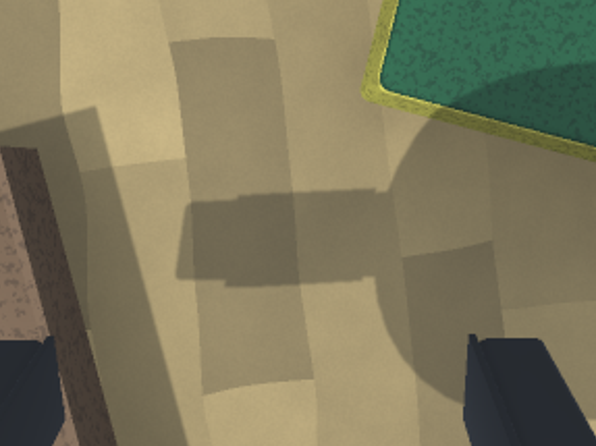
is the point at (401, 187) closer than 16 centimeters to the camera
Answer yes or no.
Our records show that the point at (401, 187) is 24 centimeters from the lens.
no

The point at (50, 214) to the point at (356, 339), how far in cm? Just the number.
11

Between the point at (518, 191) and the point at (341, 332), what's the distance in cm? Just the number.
8

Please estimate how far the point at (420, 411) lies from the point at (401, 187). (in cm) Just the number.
8

